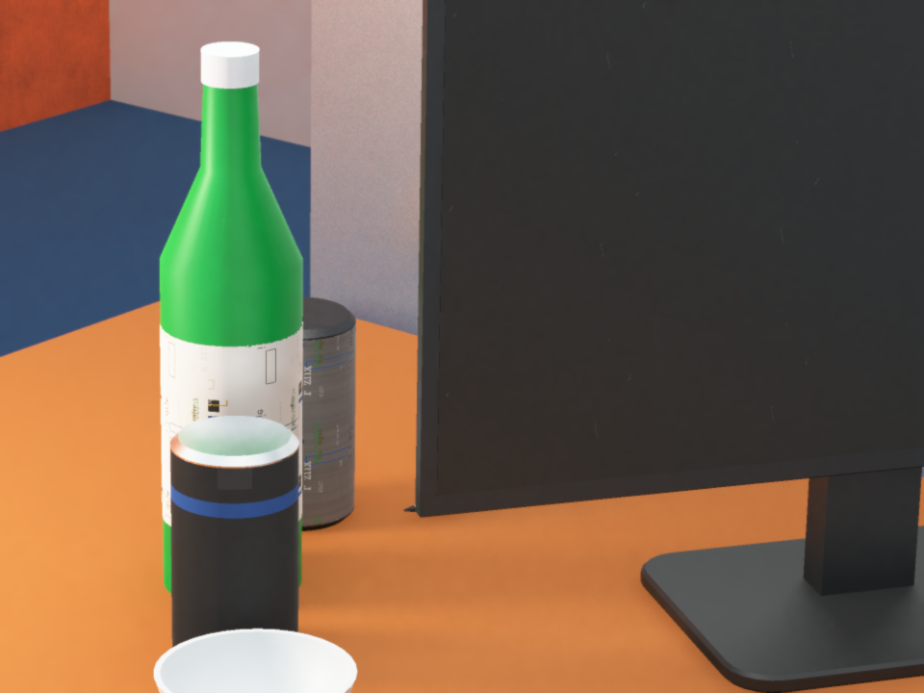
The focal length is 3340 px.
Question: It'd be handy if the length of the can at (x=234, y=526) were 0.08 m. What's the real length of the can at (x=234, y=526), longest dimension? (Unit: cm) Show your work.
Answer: Depth ≈ 171.7 cm
Edge pixels: (234, 416), (236, 629)
Apparent size = √((236 - 234)² + (629 - 416)²) = 213 px
Actual size = depth · apparent size / focal length = 171.7 · 213 / 3340 = 10.9 cm
